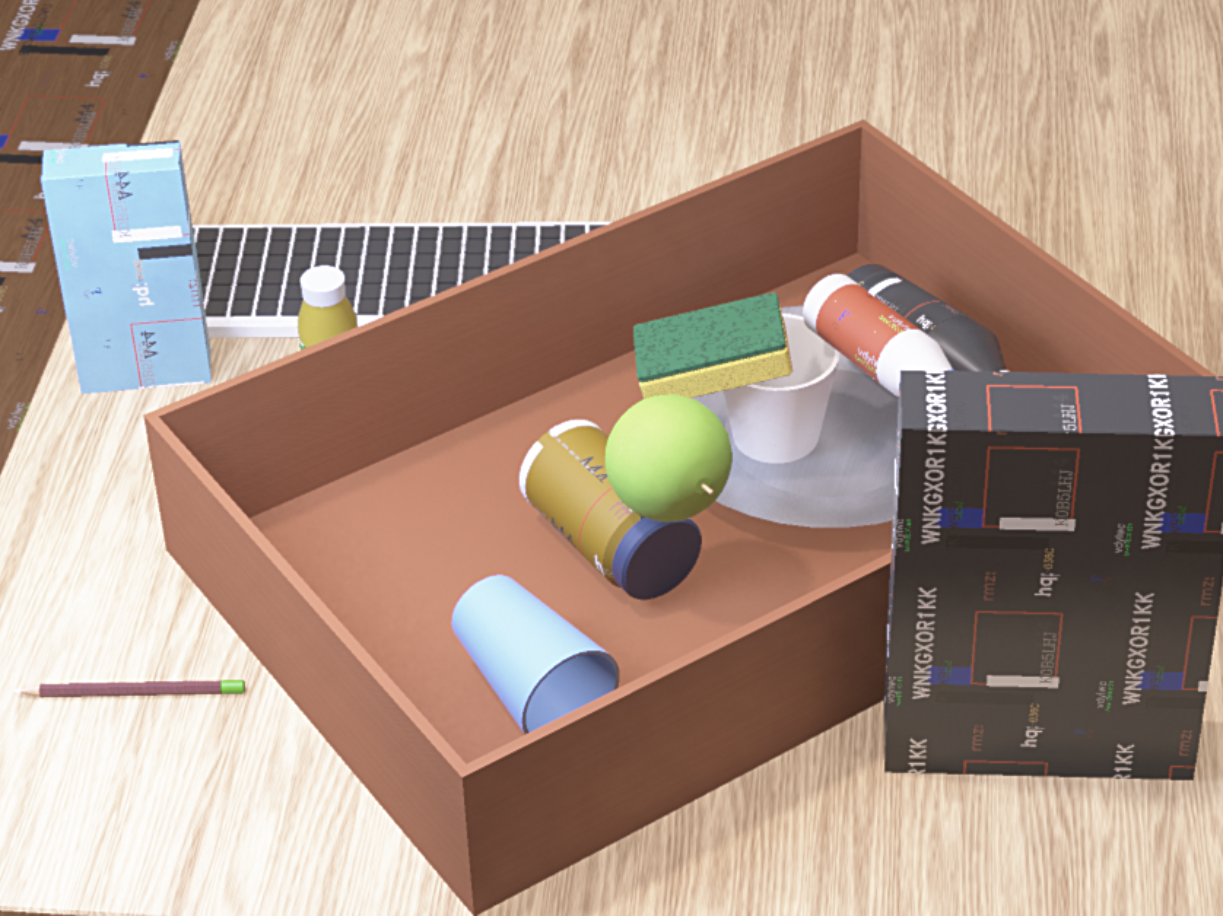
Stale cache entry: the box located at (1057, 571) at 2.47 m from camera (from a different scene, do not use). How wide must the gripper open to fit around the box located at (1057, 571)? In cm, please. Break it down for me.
Depth ≈ 165.6 cm
Opposite edges: (890, 569), (1221, 579)
Size in the image = √((1221 - 890)² + (579 - 569)²) = 331 px
Focal length ≈ 2830 px
True size = depth · size in the image / focal length = 165.6 · 331 / 2830 = 19.4 cm
